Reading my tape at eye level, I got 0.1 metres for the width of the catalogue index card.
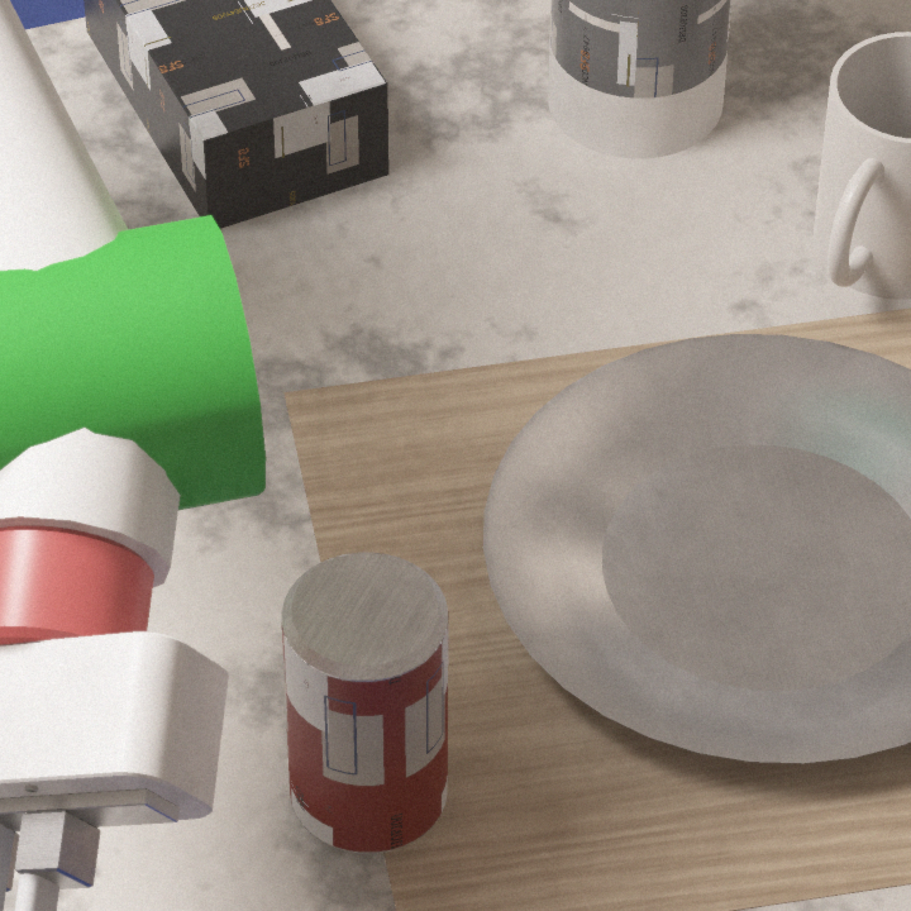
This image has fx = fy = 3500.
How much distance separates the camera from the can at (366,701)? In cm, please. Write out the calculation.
True size: about 6.4 cm
Edges: (286, 703), (447, 703)
Size in the image = 447 - 286 = 161 px
Distance from the camera = focal length * true size / size in the image = 3500 * 6.4 / 161 = 139.1 cm
